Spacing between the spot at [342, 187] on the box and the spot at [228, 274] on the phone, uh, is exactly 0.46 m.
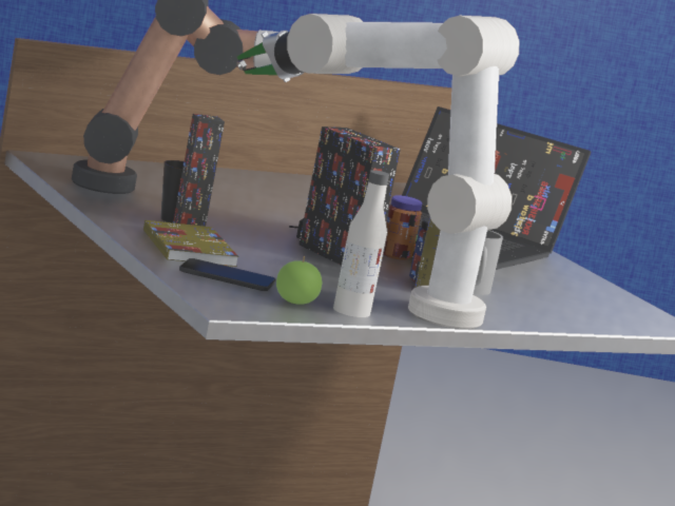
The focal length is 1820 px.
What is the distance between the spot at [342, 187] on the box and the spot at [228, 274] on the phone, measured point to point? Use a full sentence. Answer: From the spot at [342, 187] on the box to the spot at [228, 274] on the phone it is 0.46 m.
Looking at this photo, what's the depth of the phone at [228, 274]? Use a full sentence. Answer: In camera coordinates, the phone at [228, 274] has a depth of 4.11 m.
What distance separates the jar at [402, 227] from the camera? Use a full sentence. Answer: In camera coordinates, the jar at [402, 227] has a depth of 4.58 m.
